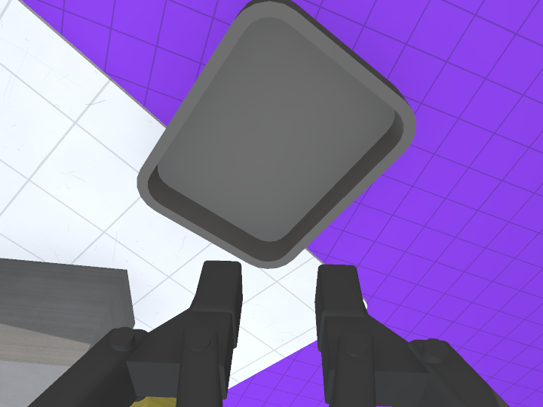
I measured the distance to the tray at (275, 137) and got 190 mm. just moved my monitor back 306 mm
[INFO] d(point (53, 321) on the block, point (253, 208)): 119 mm
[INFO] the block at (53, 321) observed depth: 210 mm
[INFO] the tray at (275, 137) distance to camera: 190 mm
